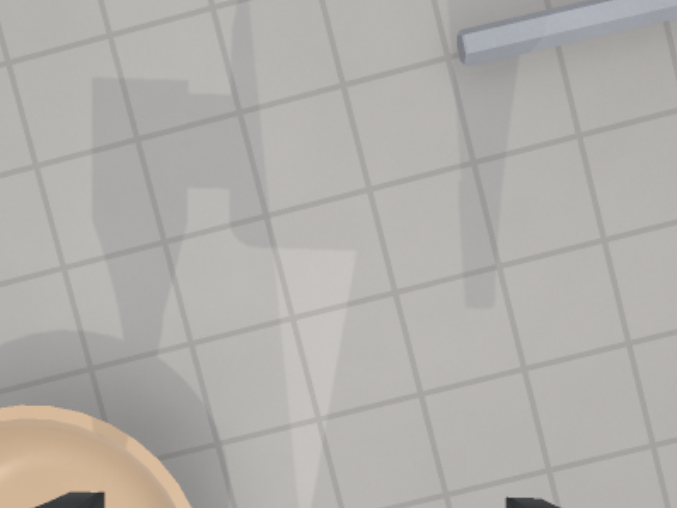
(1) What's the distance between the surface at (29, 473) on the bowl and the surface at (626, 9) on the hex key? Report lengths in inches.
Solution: 7
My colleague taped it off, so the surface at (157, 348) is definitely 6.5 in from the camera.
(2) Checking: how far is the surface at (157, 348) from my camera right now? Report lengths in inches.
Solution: 6.5
